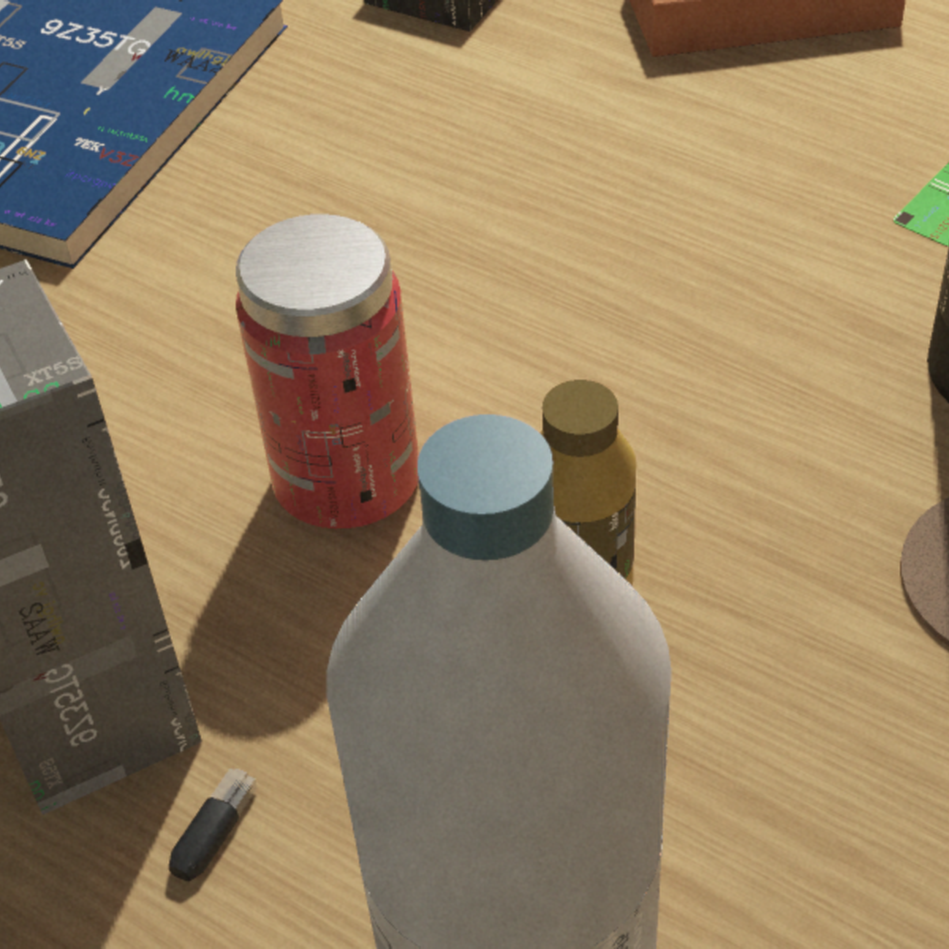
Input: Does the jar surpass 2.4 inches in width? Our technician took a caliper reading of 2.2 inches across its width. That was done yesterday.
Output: Nope.
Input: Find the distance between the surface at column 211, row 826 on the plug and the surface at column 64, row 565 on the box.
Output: It comes to 4.3 inches.
